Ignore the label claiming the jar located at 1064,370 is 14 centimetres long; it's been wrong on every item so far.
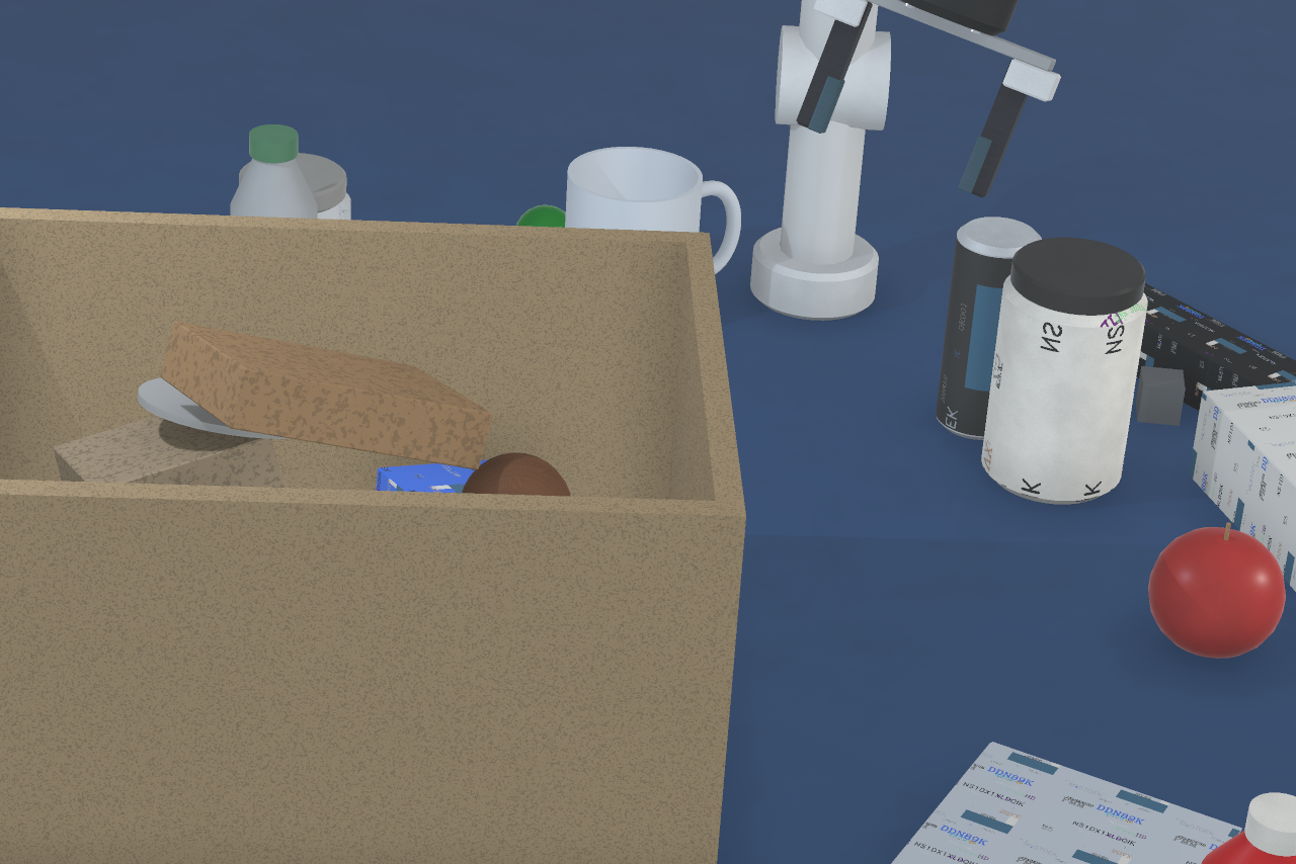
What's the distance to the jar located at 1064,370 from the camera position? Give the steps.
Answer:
Actual size ~ 16.1 cm
Endpoints: (1048, 503), (1082, 239)
Size in the image = sqrt((1082 - 1048)**2 + (503 - 239)**2) = 266 px
Focal length ~ 3020 px
Distance = focal length * actual size / size in the image = 3020 * 16.1 / 266 = 182.8 cm
